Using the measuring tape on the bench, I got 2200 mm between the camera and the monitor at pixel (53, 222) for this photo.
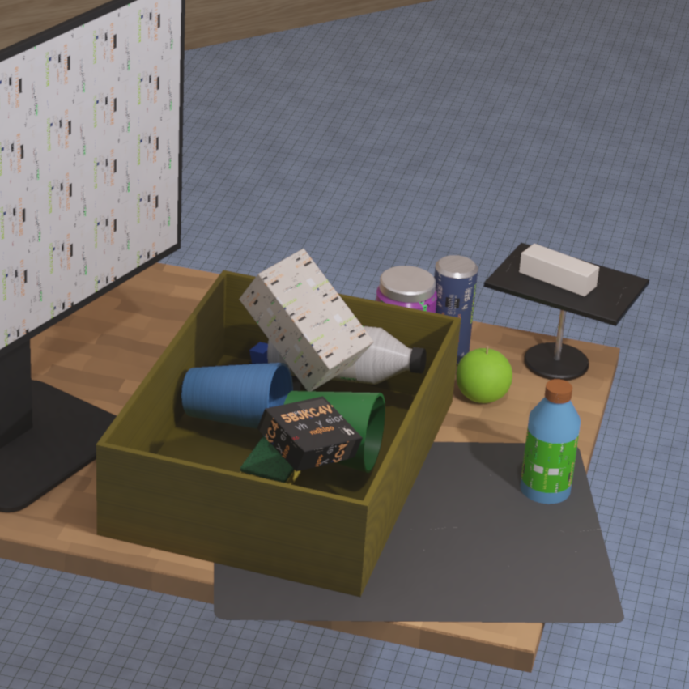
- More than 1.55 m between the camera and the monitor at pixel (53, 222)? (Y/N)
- Y.
